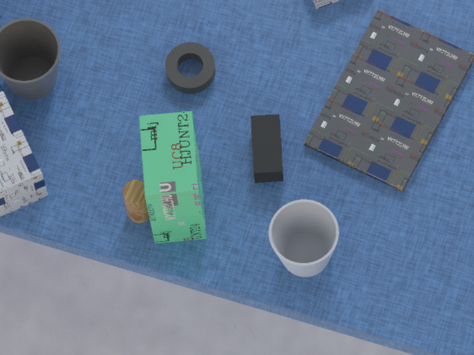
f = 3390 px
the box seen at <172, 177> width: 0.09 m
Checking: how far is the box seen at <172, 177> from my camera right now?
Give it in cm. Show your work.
True size = 9.0 cm (from the question)
Opposite edges: (143, 180), (201, 174)
Apparent size = sqrt((201 - 143)^2 + (180 - 174)^2) = 58 px
Distance from the camera = focal length * true size / apparent size = 3390 * 9.0 / 58 = 526.0 cm
